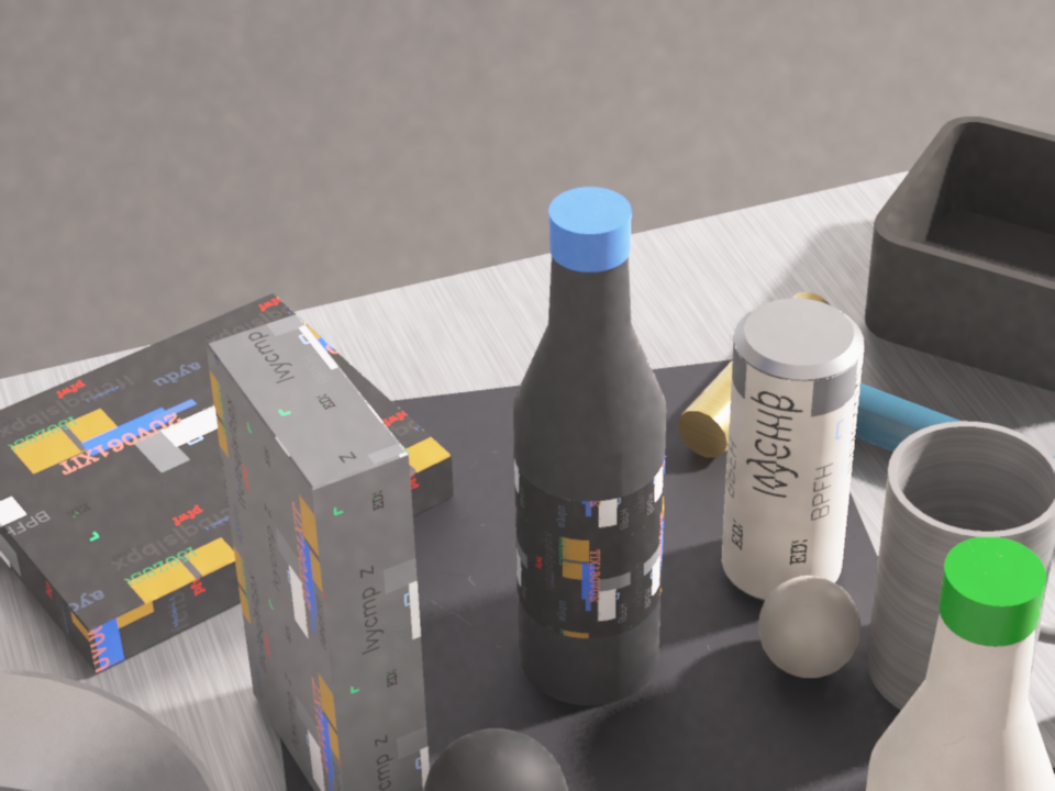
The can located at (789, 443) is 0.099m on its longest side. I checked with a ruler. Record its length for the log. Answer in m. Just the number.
0.099

